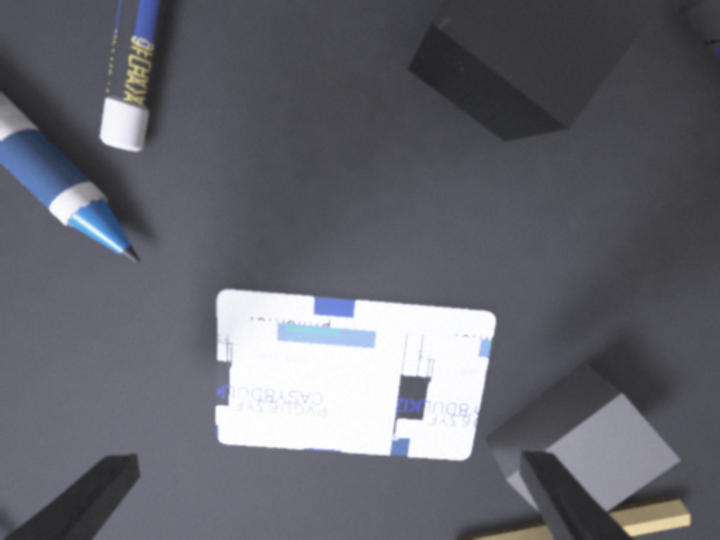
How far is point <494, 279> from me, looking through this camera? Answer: Maybe 11.9 cm.
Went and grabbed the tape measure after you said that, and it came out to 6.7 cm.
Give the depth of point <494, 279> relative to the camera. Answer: The stated value is 6.7 cm.
